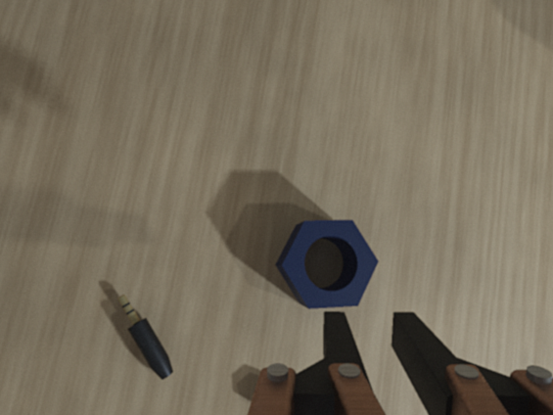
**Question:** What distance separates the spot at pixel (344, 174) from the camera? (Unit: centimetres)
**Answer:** Seen from the camera, the spot at pixel (344, 174) lies at a depth of 19.7 cm.

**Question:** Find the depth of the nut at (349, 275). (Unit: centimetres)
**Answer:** The nut at (349, 275) is at a depth of 17.6 cm.

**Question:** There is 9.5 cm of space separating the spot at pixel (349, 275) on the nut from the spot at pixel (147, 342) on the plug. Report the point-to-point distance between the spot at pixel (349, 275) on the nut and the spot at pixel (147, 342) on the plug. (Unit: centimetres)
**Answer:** Measured point to point, the spot at pixel (349, 275) on the nut and the spot at pixel (147, 342) on the plug are 9.5 cm apart.

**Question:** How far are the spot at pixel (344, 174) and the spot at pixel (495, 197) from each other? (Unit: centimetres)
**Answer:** The direct distance between the spot at pixel (344, 174) and the spot at pixel (495, 197) works out to 8.6 cm.

